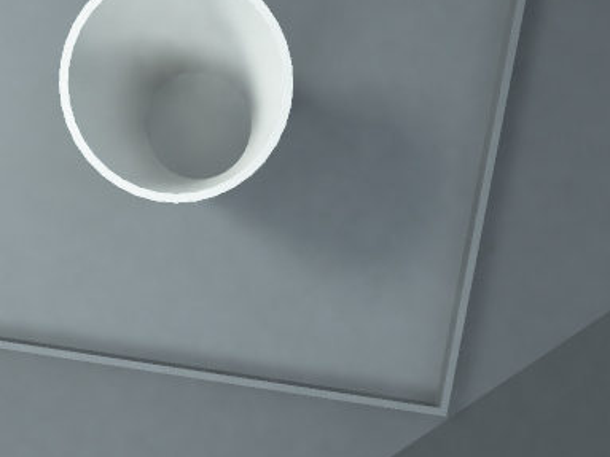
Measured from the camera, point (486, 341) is 28.5 centimetres away.
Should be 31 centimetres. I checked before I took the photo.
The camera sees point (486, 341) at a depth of 31 centimetres.
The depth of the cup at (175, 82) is 28.9 centimetres.
